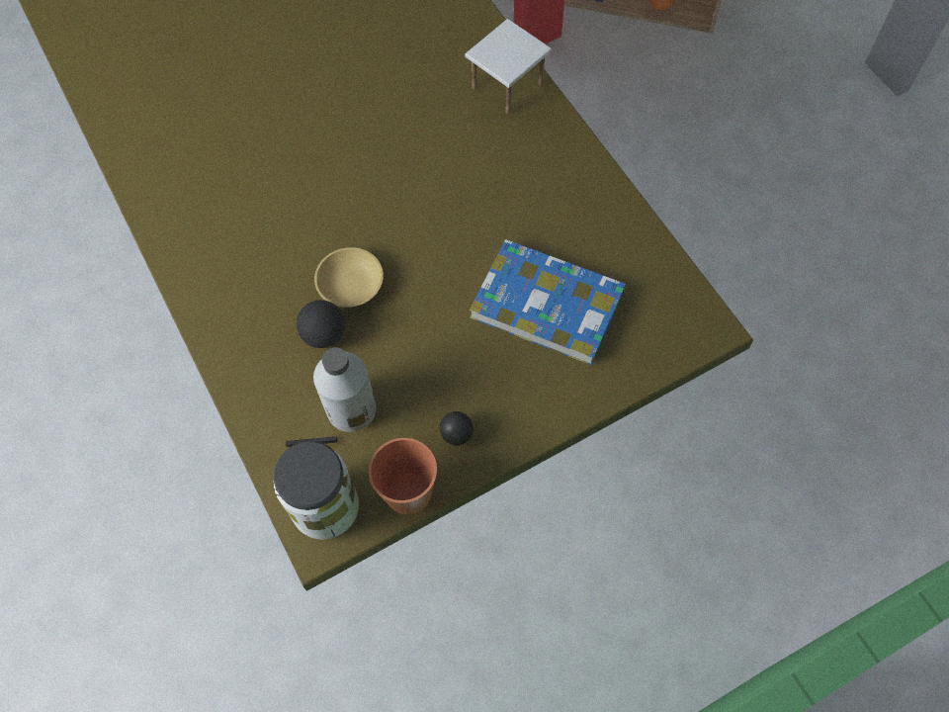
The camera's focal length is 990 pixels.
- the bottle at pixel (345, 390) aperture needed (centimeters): 6.1
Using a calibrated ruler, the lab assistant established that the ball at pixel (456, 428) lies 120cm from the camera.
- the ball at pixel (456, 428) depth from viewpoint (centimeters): 120
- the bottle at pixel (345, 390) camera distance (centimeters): 114.6
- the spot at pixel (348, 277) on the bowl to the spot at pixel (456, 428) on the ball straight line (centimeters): 28.1
